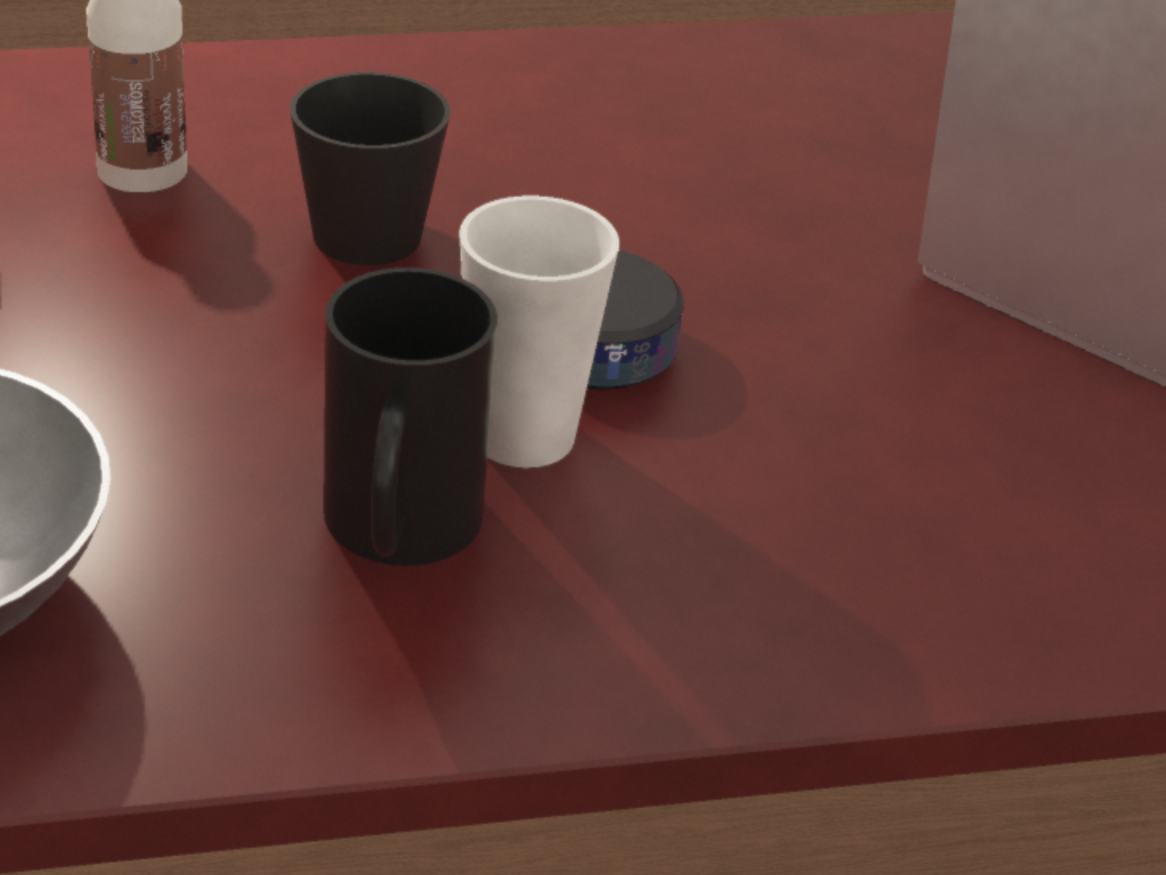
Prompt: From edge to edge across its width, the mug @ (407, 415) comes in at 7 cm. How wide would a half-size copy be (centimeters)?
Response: 3.5 cm.

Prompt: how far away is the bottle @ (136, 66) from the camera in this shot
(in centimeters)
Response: 103.2 cm.

